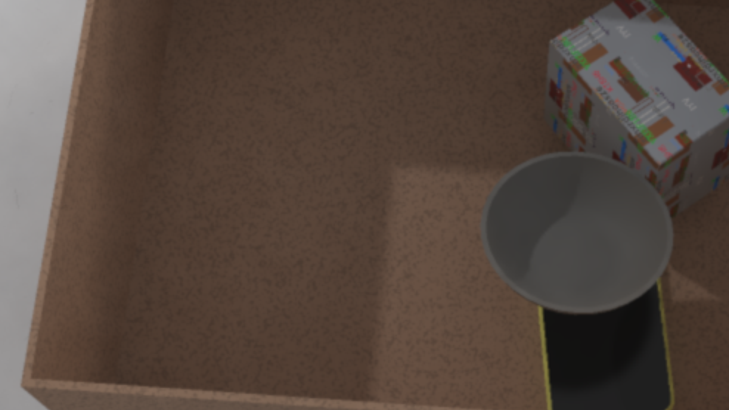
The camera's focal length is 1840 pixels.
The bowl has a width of 10.2 centimetres.
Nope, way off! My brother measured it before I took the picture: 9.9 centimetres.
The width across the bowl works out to 9.9 centimetres.
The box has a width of 8.2 centimetres.
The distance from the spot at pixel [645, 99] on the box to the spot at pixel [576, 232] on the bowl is 8.1 centimetres.
